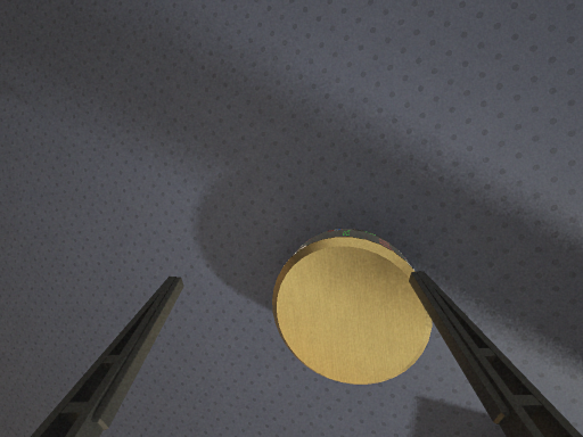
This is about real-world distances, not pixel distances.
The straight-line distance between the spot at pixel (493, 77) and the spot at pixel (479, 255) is 3.8 inches.
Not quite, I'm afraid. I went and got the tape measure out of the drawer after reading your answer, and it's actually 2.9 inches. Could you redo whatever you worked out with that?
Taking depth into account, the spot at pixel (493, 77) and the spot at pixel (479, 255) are 2.9 inches apart.
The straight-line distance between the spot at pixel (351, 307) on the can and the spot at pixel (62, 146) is 8.1 inches.
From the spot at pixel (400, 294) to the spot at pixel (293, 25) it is 5.1 inches.
